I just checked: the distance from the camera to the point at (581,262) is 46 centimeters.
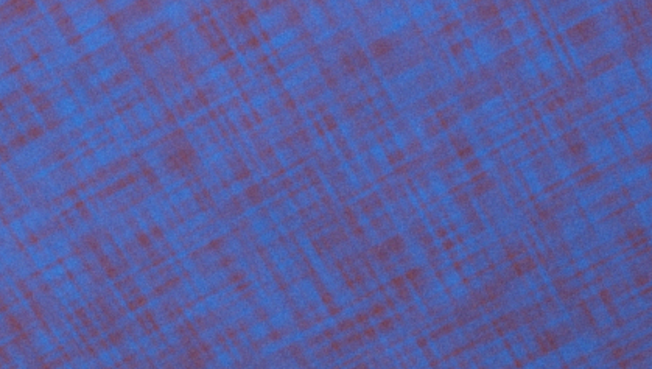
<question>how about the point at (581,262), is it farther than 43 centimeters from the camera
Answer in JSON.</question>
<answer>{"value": true}</answer>
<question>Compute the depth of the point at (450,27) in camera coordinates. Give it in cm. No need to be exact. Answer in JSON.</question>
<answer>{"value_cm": 42}</answer>
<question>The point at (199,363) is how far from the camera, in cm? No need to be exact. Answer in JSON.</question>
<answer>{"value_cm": 46}</answer>
